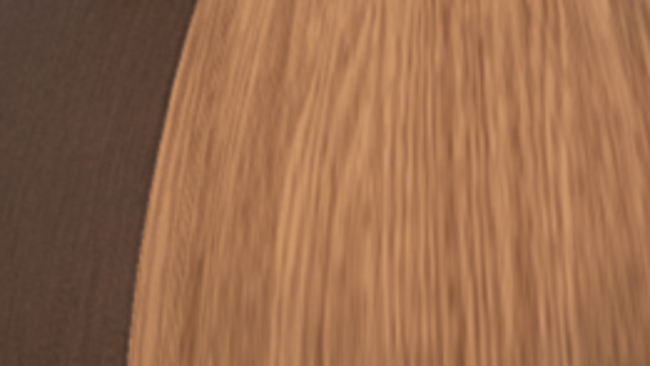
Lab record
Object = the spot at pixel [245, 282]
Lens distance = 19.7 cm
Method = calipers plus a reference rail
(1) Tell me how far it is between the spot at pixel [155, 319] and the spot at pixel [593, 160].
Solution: Straight line: 16.3 cm.
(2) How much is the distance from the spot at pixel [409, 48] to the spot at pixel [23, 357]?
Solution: I get 155.1 cm.
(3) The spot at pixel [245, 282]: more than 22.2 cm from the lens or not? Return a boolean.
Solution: False
